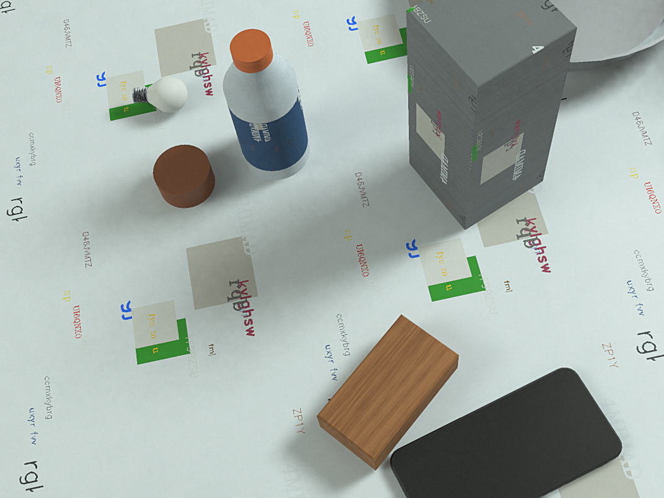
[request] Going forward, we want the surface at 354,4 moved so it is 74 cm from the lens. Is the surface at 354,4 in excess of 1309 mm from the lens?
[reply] No
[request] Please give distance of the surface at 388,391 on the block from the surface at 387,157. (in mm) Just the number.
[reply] 216
